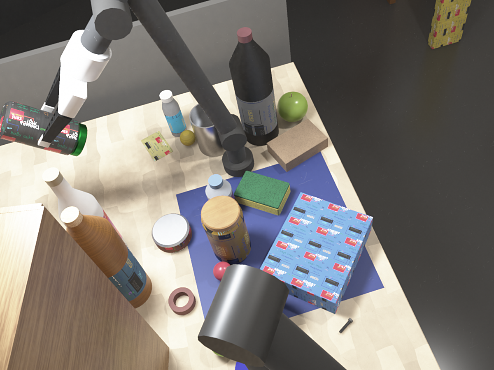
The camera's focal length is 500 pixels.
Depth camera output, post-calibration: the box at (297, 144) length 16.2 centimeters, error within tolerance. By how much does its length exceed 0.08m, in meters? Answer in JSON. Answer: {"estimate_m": 0.082}
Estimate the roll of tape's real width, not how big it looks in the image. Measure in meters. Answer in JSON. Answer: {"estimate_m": 0.066}
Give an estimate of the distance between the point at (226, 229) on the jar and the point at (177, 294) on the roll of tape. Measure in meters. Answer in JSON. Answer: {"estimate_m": 0.245}
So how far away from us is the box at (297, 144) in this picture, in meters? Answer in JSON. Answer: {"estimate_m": 1.49}
